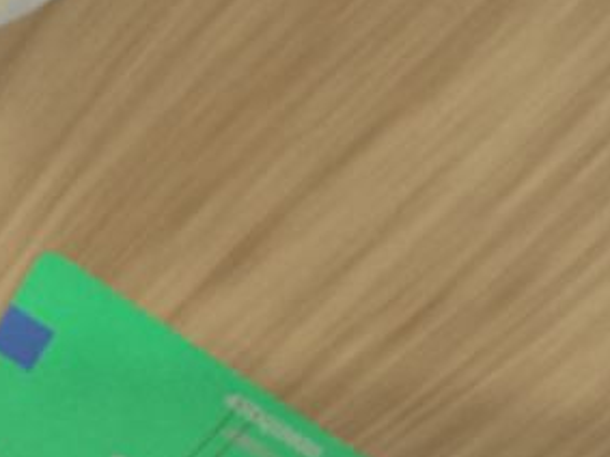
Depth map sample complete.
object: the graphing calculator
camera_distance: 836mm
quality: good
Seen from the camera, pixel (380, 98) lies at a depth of 100mm.
